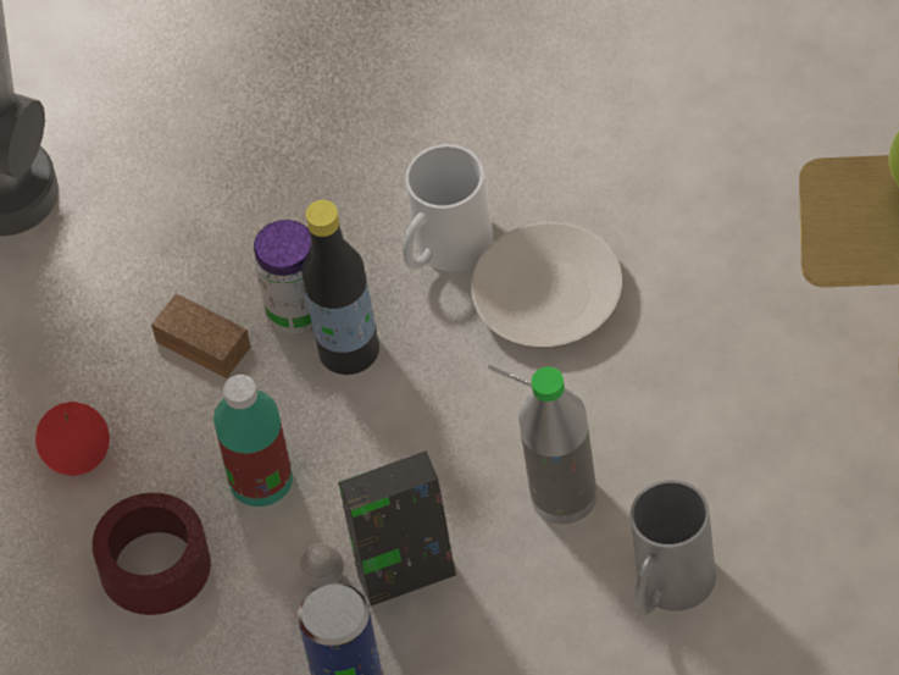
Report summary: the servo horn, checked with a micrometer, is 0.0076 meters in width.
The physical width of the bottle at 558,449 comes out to 0.06 meters.
